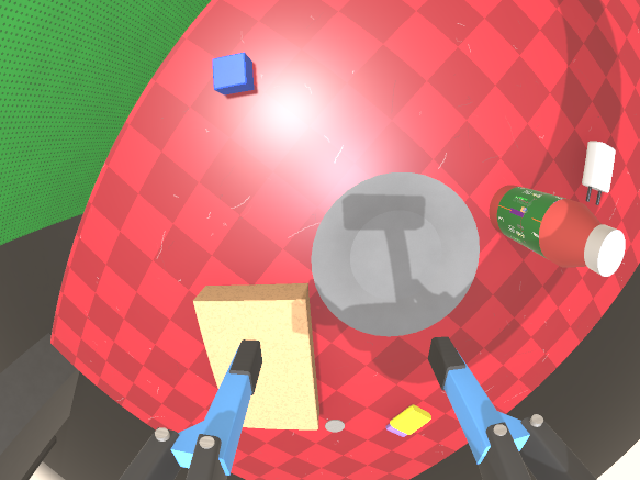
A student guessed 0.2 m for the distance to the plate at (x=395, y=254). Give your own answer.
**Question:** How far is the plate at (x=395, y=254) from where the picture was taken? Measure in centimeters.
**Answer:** Looks like 26 cm.

